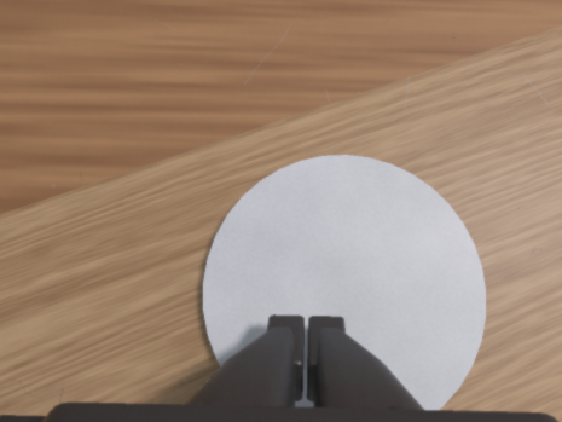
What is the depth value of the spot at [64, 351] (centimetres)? Roughly 14.4 cm.
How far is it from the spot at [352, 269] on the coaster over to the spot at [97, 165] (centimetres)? Roughly 9.5 cm.
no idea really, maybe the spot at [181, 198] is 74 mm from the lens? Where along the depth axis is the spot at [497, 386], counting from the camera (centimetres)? Roughly 13.9 cm.
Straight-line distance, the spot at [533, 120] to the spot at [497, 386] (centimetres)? Roughly 9.6 cm.
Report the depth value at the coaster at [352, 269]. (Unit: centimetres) Roughly 14.5 cm.
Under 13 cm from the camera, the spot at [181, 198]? No.
